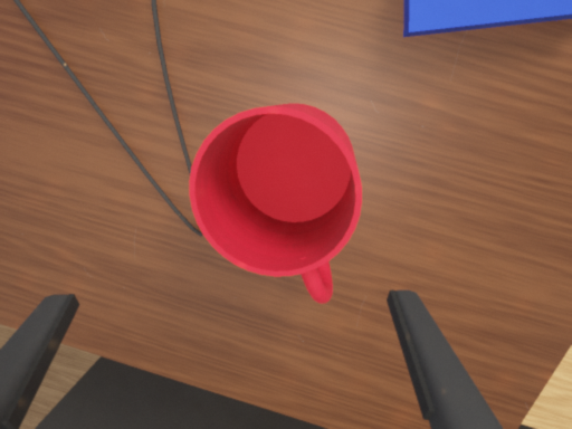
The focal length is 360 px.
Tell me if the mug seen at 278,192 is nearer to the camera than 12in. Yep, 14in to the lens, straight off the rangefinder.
no
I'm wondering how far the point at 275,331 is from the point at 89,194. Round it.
~10in
